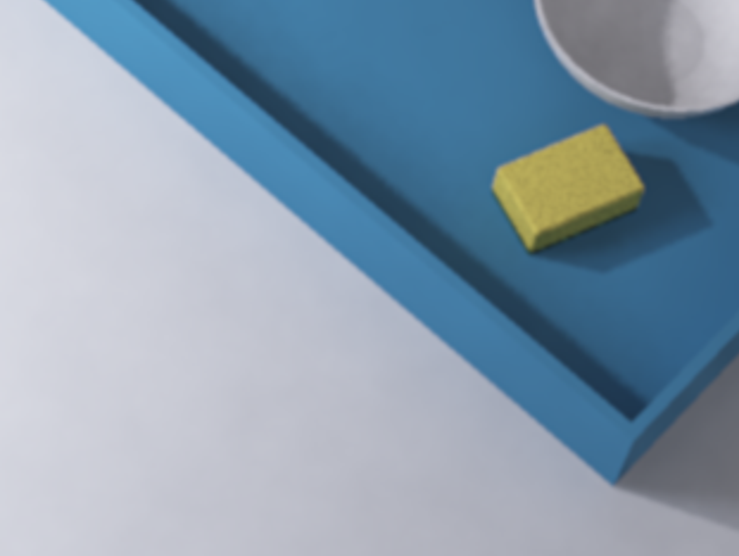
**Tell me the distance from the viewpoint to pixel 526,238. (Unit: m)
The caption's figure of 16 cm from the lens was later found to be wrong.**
Its depth is about 2.17 m.

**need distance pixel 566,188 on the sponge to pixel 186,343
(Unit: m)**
About 0.27 m apart.

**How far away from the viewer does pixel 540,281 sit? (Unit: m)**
Its depth is about 2.17 m.

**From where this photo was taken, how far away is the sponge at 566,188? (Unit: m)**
It's 2.16 m away.

